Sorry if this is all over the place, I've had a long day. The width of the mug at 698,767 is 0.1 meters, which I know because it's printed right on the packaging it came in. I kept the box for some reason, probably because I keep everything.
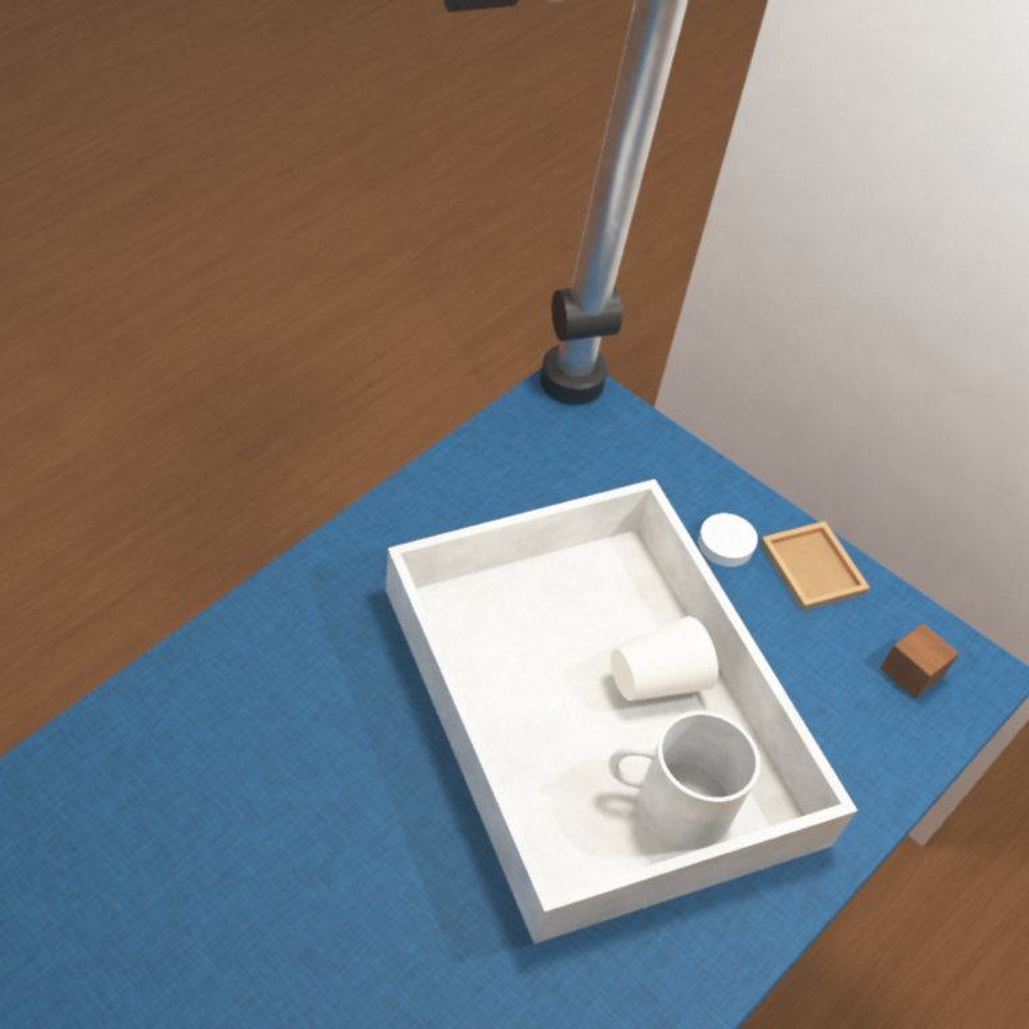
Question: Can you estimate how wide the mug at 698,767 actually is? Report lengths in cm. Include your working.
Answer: Actual size = 10.0 cm (from the question)
So the width is 10.0 cm.
